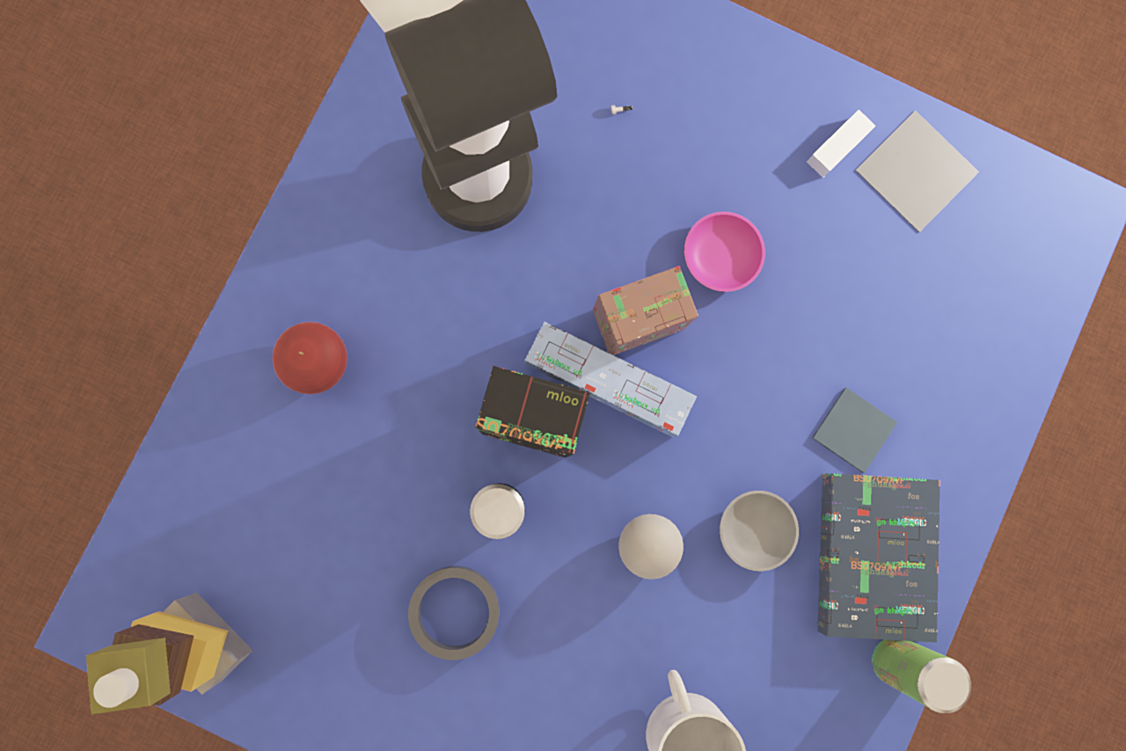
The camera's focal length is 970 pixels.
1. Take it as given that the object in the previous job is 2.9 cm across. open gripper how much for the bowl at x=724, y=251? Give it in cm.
9.1
